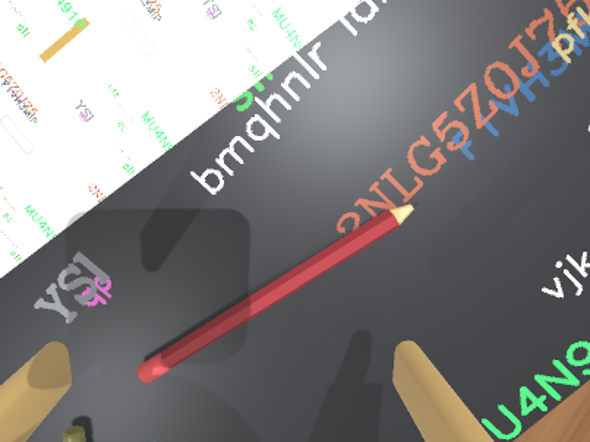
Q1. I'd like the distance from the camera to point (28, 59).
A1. approx. 143 mm

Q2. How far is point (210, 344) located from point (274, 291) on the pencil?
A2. approx. 37 mm

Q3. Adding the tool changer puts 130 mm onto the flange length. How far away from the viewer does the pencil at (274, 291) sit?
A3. approx. 152 mm

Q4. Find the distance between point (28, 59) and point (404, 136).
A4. approx. 135 mm

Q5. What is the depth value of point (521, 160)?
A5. approx. 158 mm

